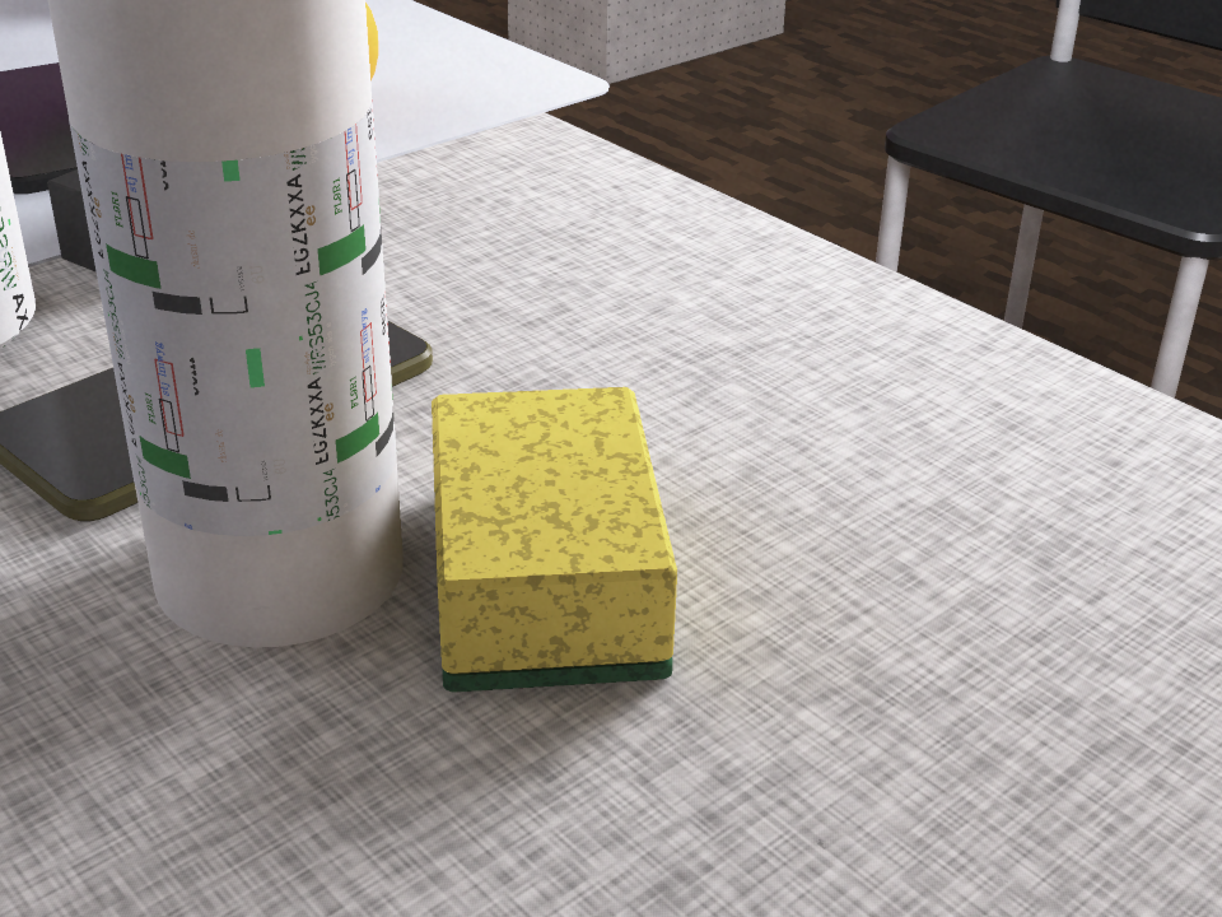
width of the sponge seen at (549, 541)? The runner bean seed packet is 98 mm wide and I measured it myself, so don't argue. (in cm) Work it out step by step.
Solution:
Distance ~ 43.9 cm
Edge pixels: (436, 543), (668, 532)
Size in the image = sqrt((668 - 436)**2 + (543 - 532)**2) = 232 px
Focal length ~ 1580 px
Physical size = distance * size in the image / focal length = 43.9 * 232 / 1580 = 6.4 cm
